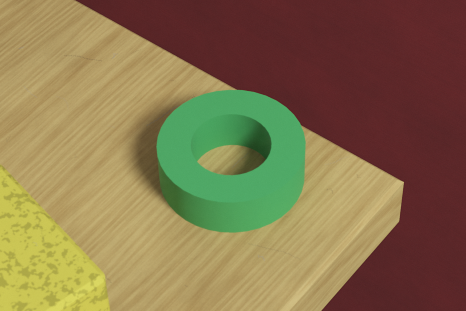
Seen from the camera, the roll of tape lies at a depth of 527 millimeters.
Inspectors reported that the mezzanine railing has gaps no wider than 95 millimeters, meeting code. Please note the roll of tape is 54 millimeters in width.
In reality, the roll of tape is 54 millimeters wide.
